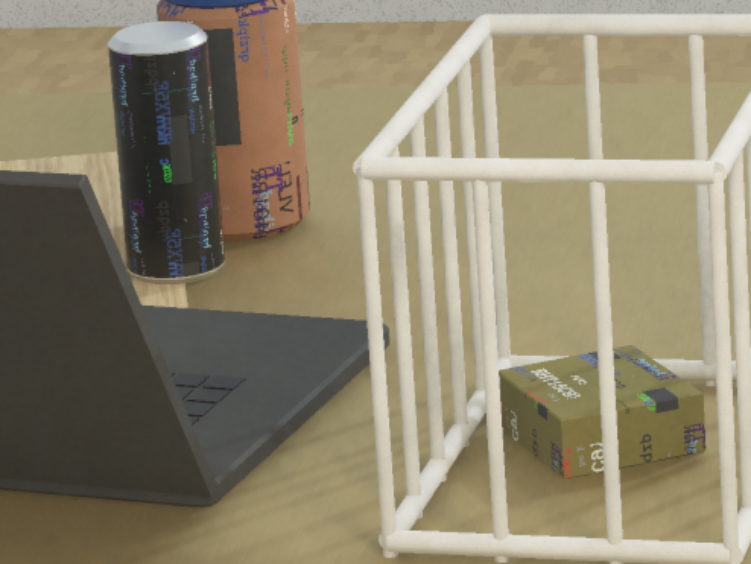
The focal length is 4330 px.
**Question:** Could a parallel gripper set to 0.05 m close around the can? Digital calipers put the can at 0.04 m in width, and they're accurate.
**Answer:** yes

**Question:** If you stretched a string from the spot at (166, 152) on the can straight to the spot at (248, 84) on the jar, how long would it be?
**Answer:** 0.06 m

